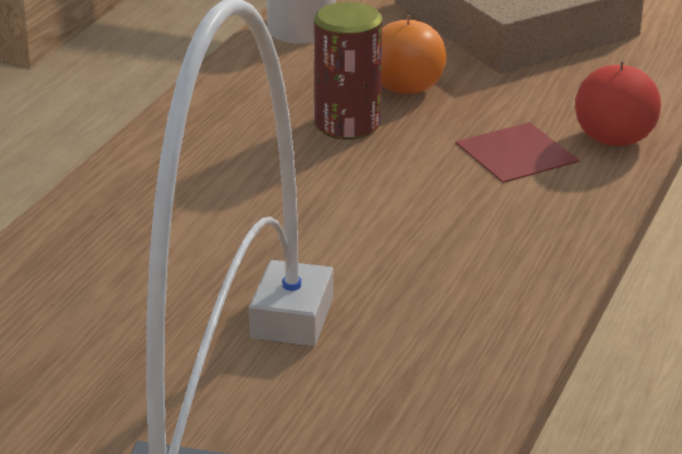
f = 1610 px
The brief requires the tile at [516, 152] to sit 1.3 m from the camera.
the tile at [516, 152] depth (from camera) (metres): 1.6
